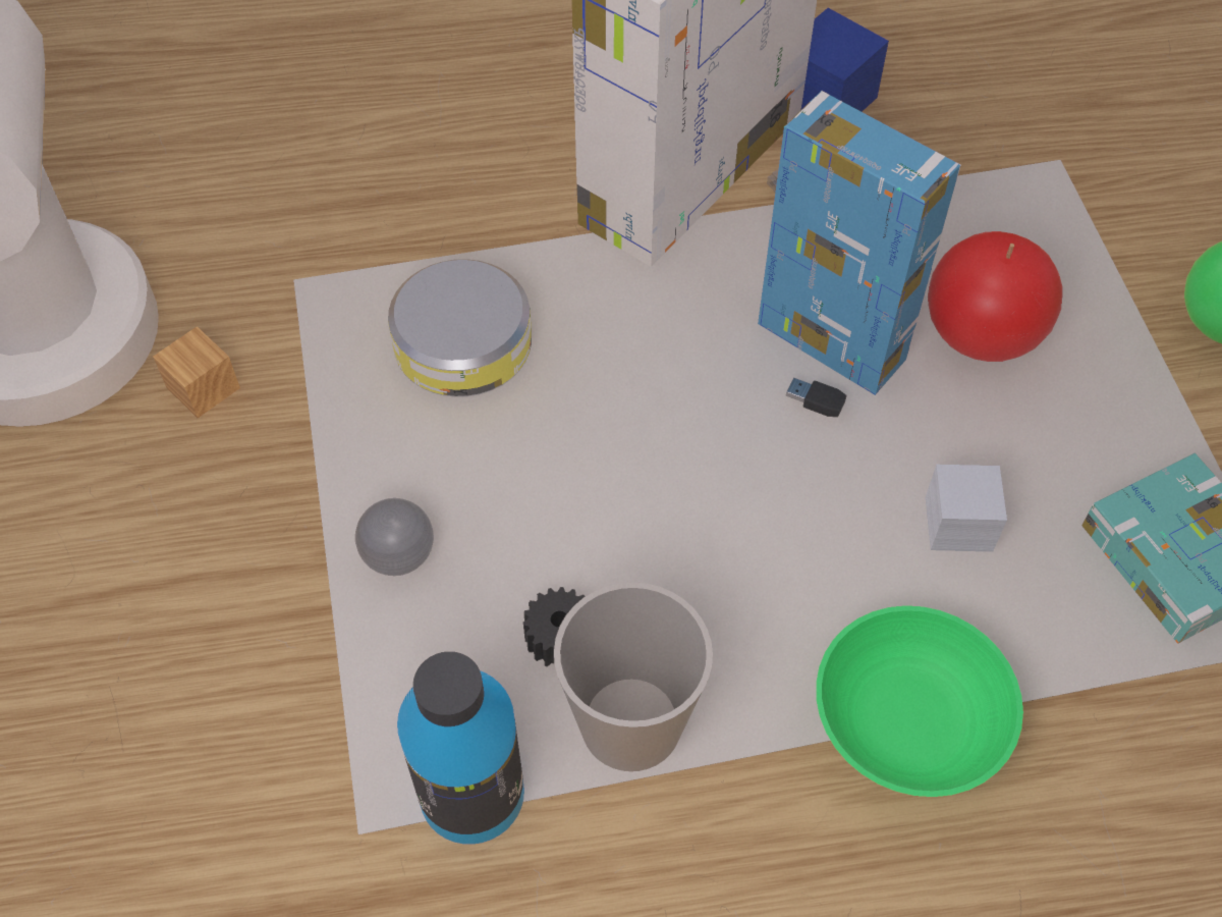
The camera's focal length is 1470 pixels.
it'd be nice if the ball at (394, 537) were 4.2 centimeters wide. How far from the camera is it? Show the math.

True size ≈ 4.1 cm
Endpoints: (355, 536), (433, 536)
Apparent size = 433 - 355 = 78 px
Depth = focal length × true size / apparent size = 1470 × 4.1 / 78 = 77.3 cm
